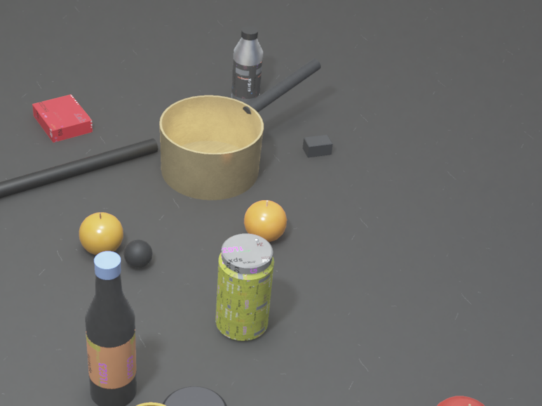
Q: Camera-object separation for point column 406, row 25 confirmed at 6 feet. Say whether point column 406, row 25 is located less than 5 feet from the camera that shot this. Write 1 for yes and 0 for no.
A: 0
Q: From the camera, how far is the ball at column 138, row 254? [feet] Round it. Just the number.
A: 4
